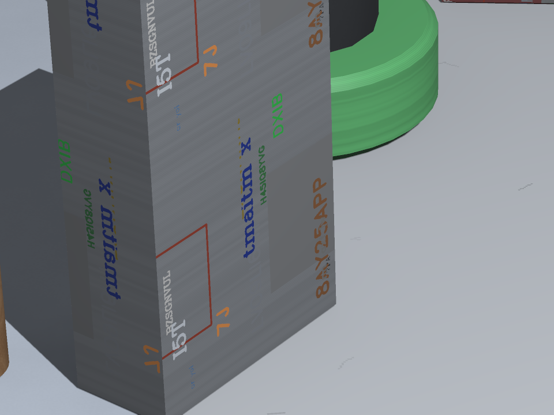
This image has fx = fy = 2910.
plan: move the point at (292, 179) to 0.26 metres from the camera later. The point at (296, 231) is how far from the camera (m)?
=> 0.97 metres
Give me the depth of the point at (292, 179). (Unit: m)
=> 0.959 metres
